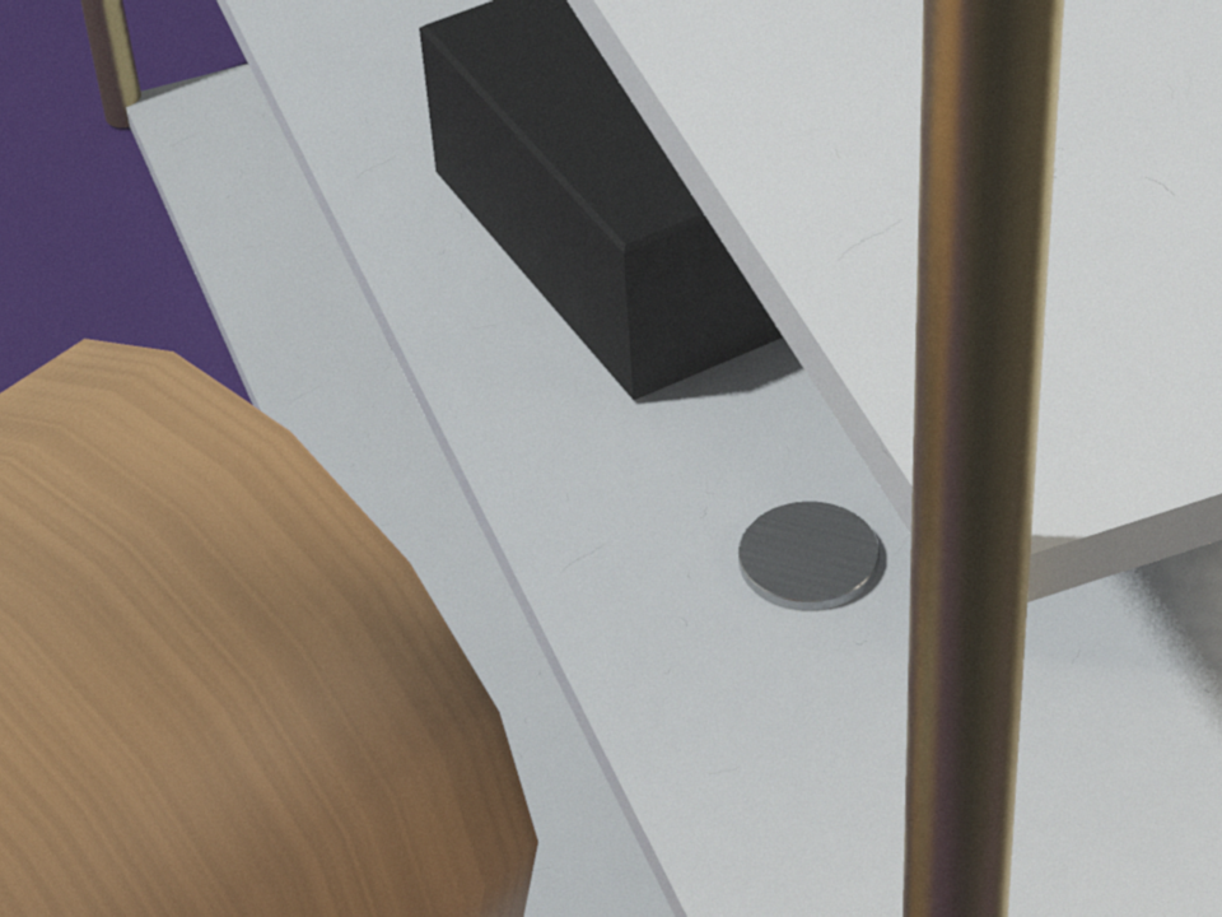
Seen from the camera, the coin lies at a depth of 43.4 centimeters.
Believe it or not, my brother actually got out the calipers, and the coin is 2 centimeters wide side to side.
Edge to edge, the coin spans 2 centimeters.
